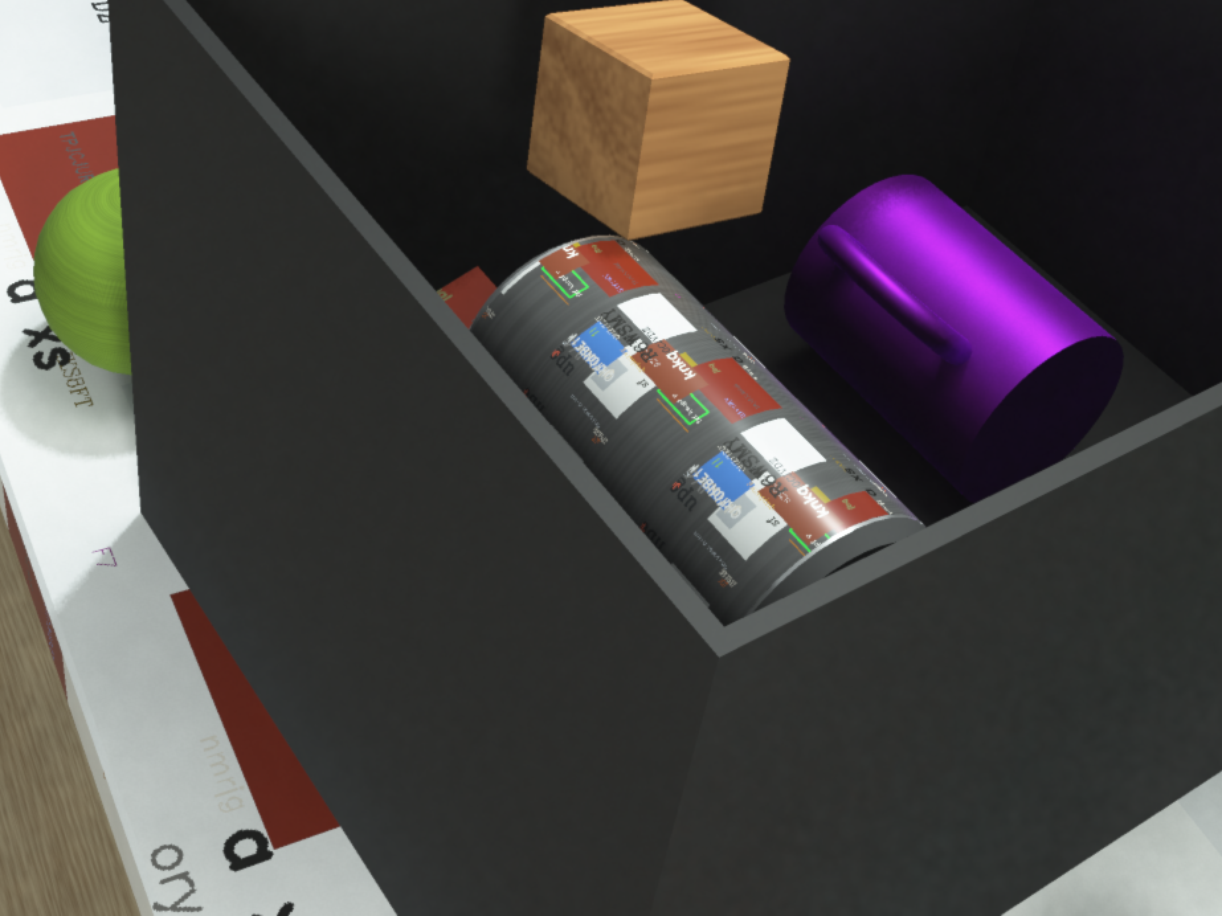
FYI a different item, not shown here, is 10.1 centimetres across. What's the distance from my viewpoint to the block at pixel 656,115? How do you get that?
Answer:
Actual size: about 6.6 cm
Endpoints: (535, 105), (775, 134)
Size in the image = sqrt((775 - 535)^2 + (134 - 105)^2) = 242 px
Focal length: about 1840 px
Depth = focal length * actual size / size in the image = 1840 * 6.6 / 242 = 50.2 cm
